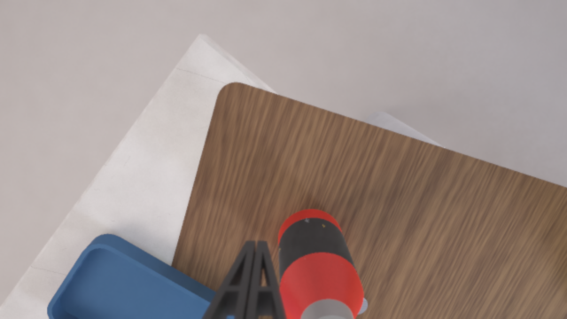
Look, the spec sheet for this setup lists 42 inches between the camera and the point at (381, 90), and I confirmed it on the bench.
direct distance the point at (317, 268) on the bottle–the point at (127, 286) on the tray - 6.8 inches
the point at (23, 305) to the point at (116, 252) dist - 4.2 inches
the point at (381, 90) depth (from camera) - 42 inches
